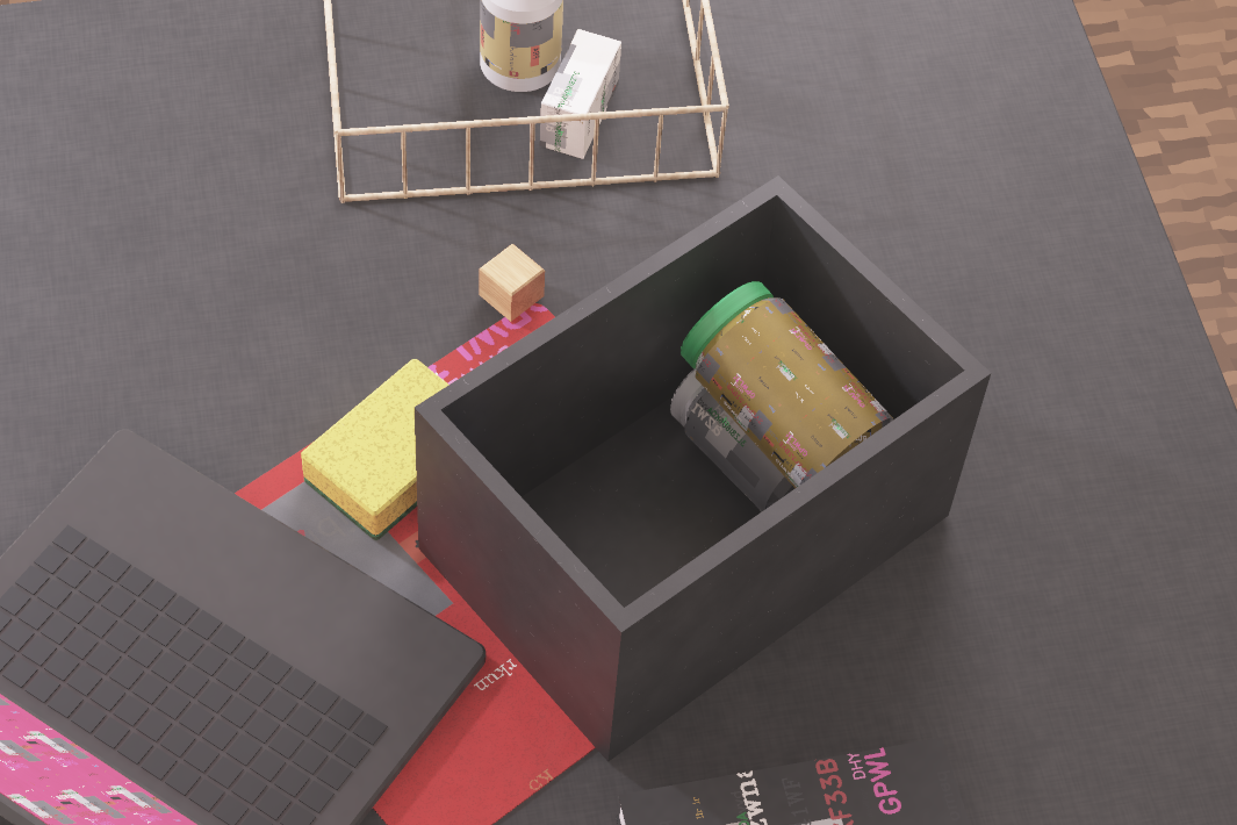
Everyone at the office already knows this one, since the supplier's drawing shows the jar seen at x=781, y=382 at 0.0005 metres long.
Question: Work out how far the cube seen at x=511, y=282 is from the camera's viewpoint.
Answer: It's about 1.78 metres away.

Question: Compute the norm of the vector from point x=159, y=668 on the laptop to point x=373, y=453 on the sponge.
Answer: I'd say 0.2 metres.

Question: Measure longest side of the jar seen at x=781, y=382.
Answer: Roughly 0.13 metres. The 0.0005 metres figure must have the wrong number or unit.

